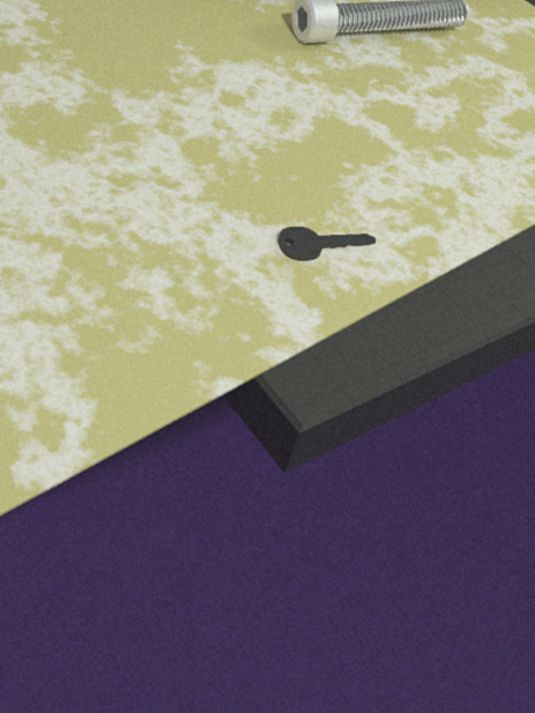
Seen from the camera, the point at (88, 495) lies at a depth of 141 centimeters.
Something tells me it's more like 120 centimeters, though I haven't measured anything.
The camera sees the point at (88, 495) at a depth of 141 centimeters.
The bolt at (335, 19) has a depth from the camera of 54 centimeters.
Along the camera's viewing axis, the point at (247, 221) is 45 centimeters out.
